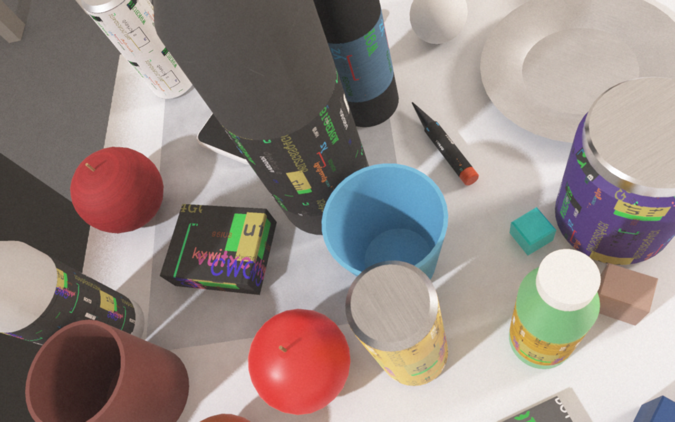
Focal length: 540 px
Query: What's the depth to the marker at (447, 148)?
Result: about 19 inches
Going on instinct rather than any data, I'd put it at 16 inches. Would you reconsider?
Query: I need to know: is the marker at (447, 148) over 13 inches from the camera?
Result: yes
